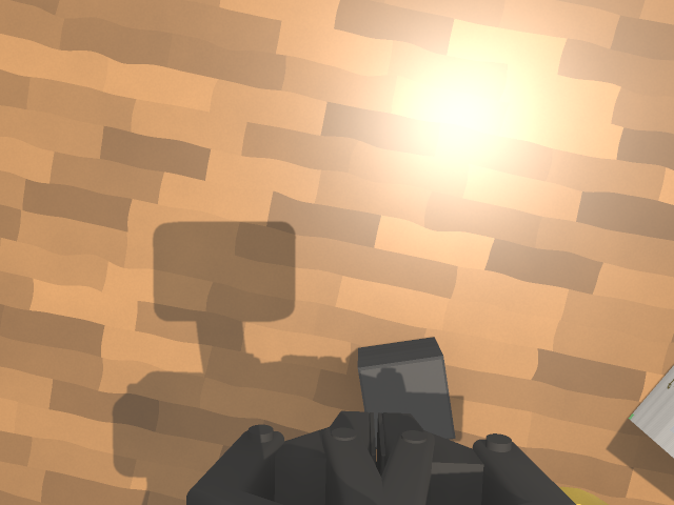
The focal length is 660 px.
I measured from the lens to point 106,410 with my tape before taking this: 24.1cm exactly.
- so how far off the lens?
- 24.1cm.
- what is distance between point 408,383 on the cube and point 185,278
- 8.7cm.
